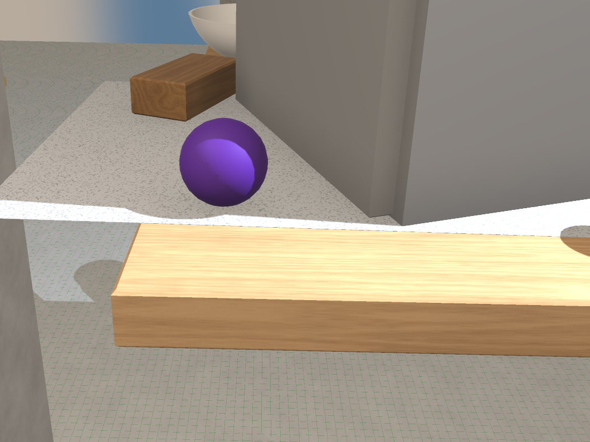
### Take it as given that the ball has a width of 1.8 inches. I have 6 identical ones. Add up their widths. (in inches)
It works out to 10.8 inches.

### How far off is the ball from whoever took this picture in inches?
13 inches.

